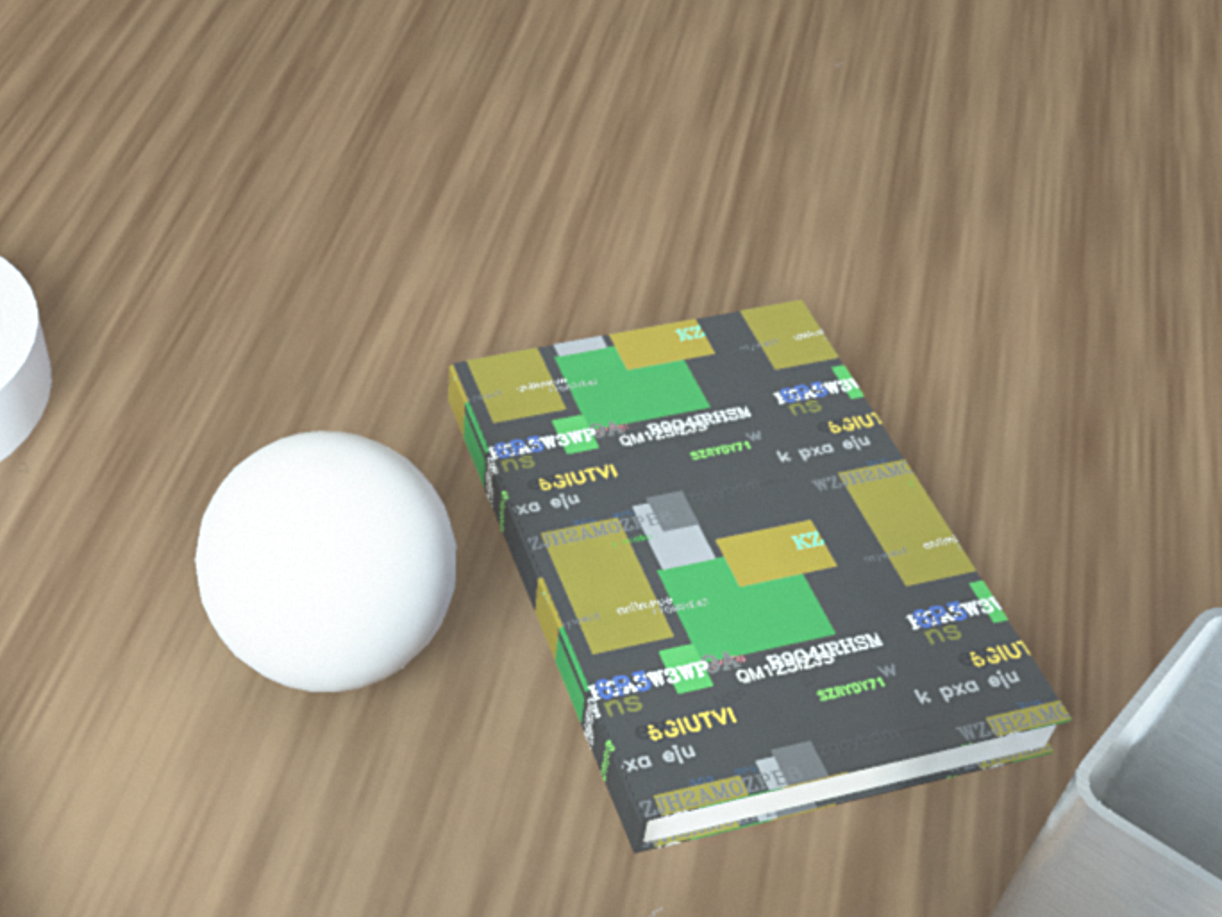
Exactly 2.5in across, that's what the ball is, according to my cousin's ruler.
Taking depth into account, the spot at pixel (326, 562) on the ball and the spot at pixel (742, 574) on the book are 4.8in apart.
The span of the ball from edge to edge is 2.5in.
